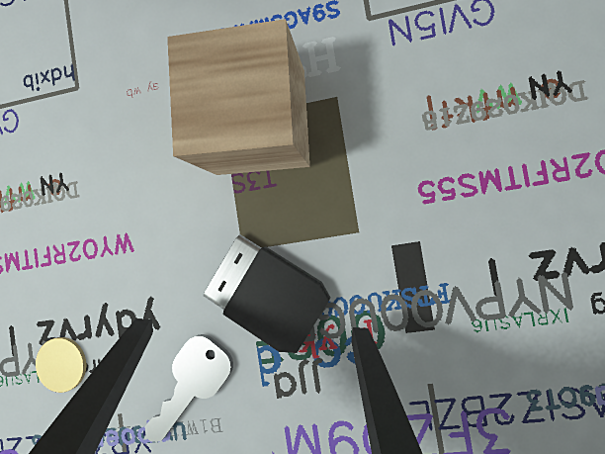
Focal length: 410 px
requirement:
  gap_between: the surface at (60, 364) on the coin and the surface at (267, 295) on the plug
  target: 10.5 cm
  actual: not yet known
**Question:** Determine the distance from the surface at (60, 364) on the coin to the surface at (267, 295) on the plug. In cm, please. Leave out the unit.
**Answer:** 9.6

